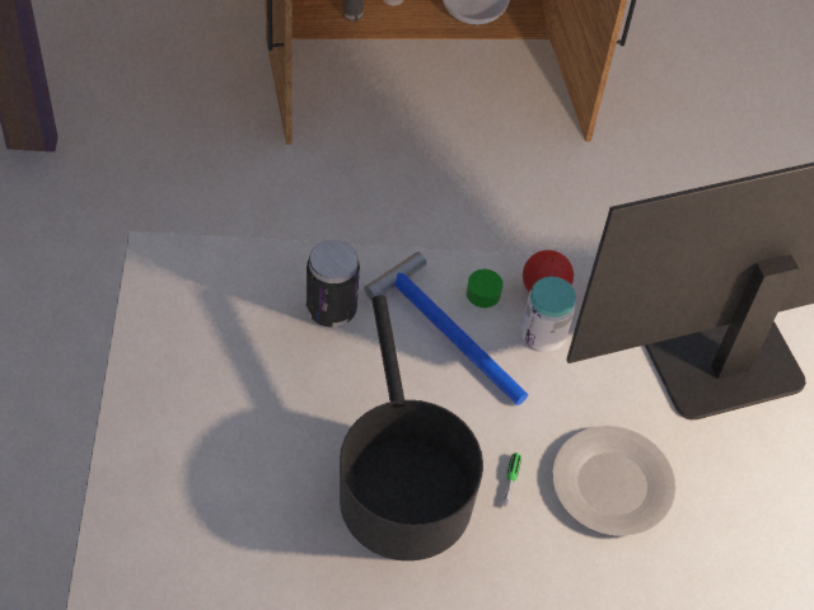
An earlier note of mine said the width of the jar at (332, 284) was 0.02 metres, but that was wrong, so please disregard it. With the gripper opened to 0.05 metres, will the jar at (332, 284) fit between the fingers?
no

